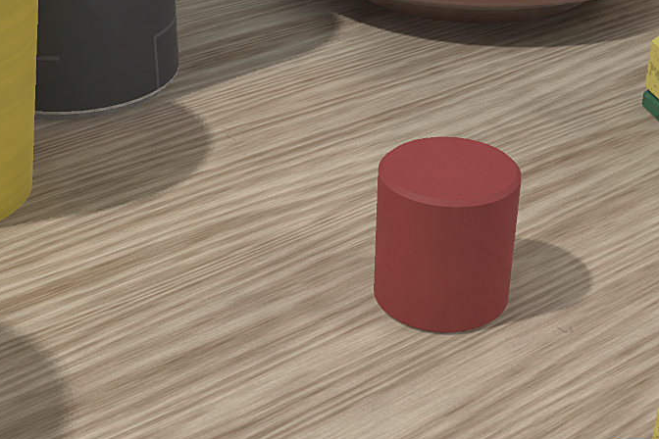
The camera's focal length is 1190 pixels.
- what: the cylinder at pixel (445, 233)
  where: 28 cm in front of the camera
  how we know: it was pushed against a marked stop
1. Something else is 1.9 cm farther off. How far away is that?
29.9 cm
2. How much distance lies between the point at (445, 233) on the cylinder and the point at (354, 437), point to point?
5.3 cm
